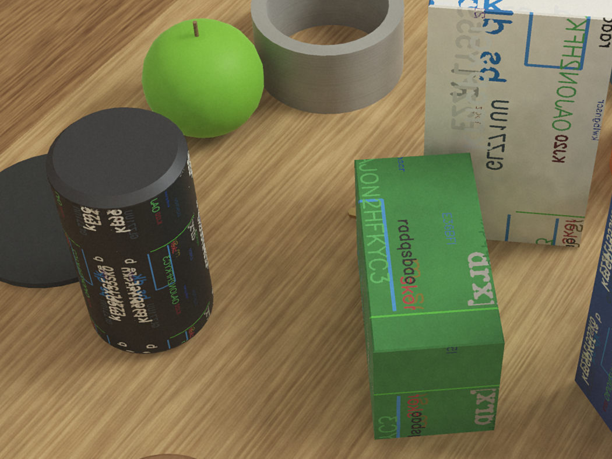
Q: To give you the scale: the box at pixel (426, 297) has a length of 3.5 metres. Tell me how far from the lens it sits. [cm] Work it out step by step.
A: 3.5 metres can't be right, so I'll go by the picture.
Physical size ≈ 14.2 cm
Opposite edges: (417, 155), (443, 434)
Size in pixels = √((443 − 417)² + (434 − 155)²) = 280 px
Focal length ≈ 1240 px
Distance = focal length × physical size / size in pixels = 1240 × 14.2 / 280 = 62.9 cm
